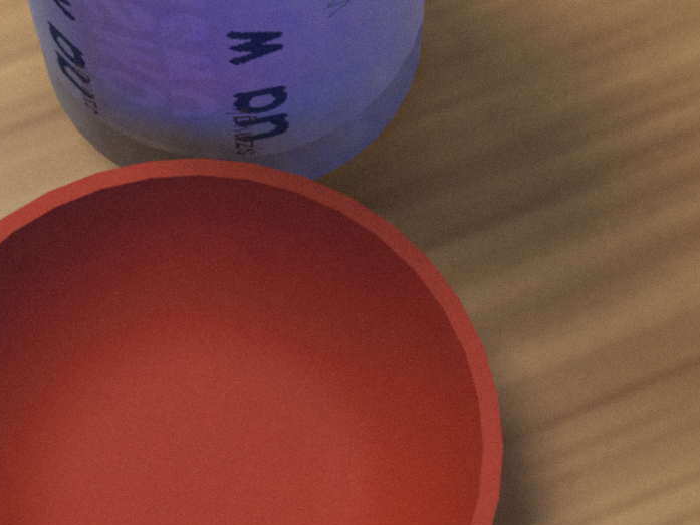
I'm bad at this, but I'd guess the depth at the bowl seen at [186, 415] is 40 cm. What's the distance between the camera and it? Approximately 34.6 cm.
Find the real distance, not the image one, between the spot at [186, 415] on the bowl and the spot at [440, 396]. I'd say 4.4 cm.
